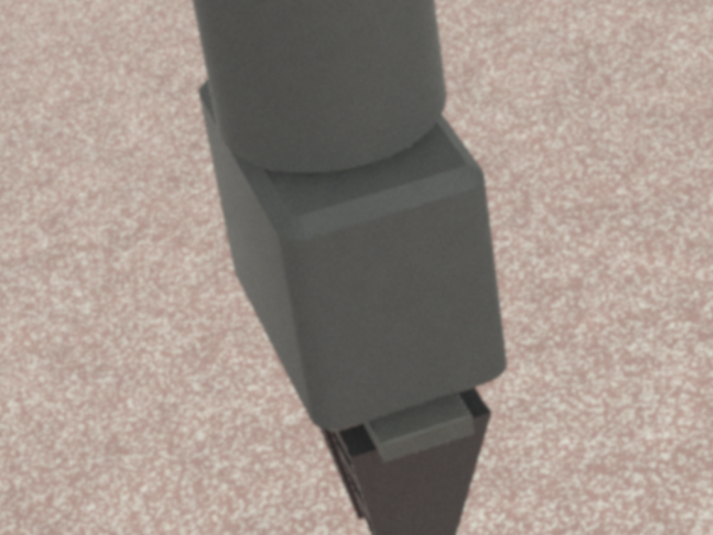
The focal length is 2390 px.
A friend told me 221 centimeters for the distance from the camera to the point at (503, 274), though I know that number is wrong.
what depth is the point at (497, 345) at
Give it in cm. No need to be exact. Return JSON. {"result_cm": 55}
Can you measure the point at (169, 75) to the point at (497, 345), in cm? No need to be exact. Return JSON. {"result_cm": 288}
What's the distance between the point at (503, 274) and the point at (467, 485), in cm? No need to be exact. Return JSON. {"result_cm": 211}
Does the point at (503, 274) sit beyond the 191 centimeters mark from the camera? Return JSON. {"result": true}
